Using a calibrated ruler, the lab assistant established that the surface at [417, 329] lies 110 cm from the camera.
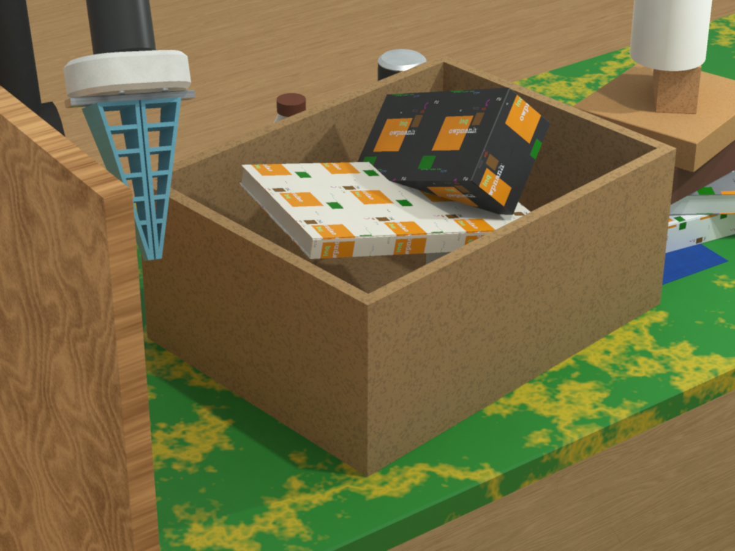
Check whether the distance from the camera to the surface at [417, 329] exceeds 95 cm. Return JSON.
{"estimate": true}
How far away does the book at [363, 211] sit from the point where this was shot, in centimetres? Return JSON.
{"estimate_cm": 118}
